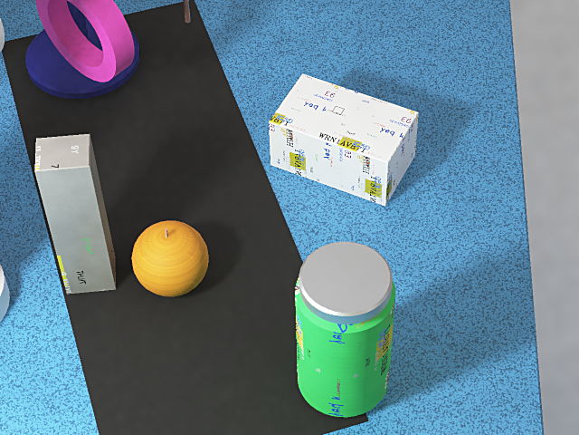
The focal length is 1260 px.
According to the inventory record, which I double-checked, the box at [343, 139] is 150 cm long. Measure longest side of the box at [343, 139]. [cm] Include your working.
150 cm can't be right, so I'll go by the picture.
Distance from the camera ≈ 125.3 cm
Endpoints: (274, 113), (410, 162)
Size in the image = √((410 - 274)² + (162 - 113)²) = 145 px
Real size = distance from the camera · size in the image / focal length = 125.3 · 145 / 1260 = 14.4 cm
